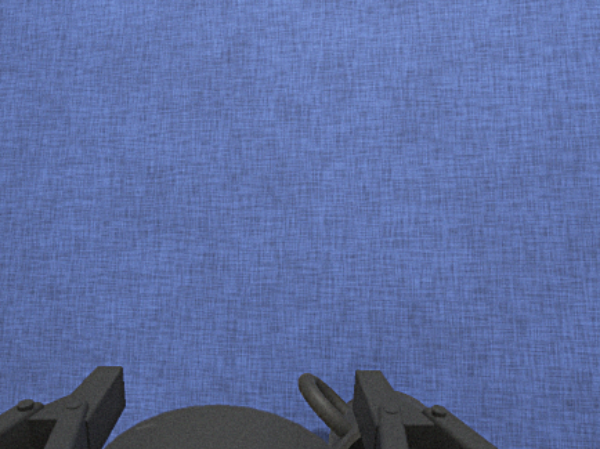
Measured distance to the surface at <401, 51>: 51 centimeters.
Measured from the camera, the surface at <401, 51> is 51 centimeters away.
